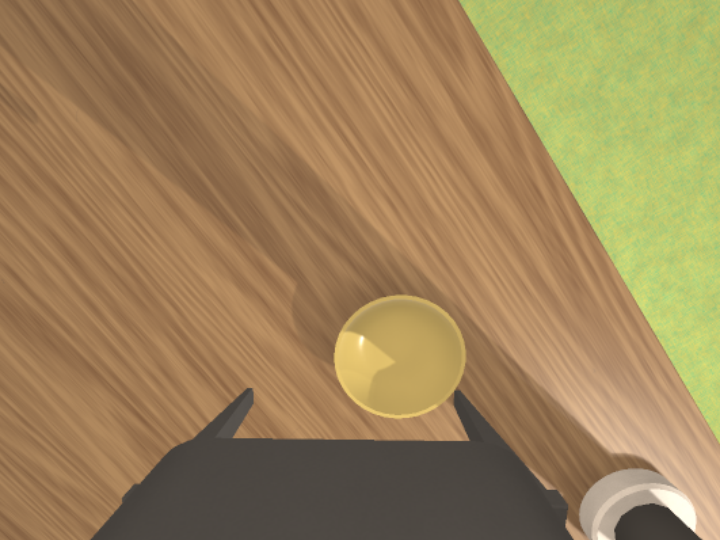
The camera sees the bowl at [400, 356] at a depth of 266 mm.
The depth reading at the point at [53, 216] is 260 mm.
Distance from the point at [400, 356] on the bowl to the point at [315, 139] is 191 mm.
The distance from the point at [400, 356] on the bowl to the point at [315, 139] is 191 mm.
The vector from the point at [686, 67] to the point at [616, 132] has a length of 268 mm.
